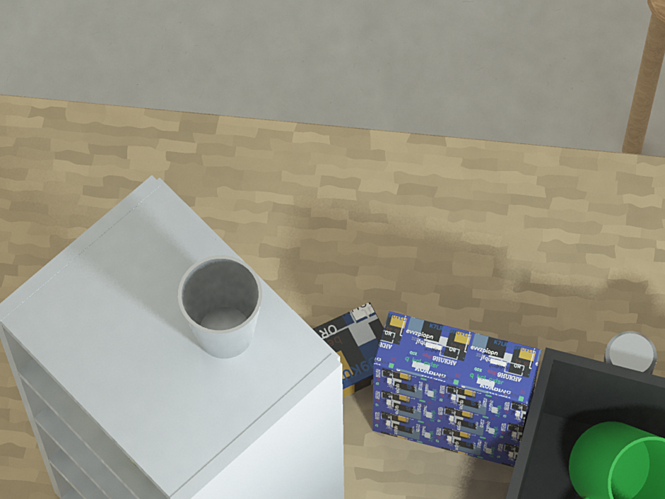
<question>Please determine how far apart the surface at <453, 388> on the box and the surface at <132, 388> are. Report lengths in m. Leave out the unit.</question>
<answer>0.46</answer>
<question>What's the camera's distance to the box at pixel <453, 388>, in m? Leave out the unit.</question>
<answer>2.69</answer>
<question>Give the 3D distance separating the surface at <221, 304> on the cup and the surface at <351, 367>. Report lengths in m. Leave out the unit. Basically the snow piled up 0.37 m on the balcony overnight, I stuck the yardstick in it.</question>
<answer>0.54</answer>
